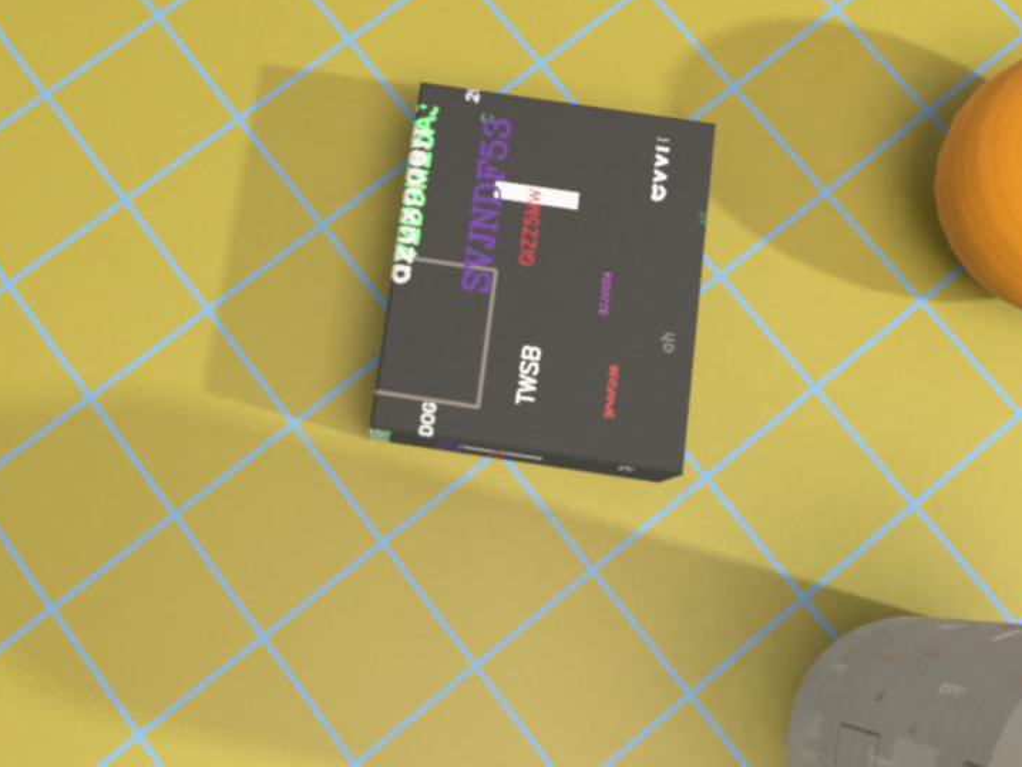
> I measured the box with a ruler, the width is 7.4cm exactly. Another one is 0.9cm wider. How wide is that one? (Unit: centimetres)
8.3cm
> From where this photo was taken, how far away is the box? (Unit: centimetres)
34.2cm
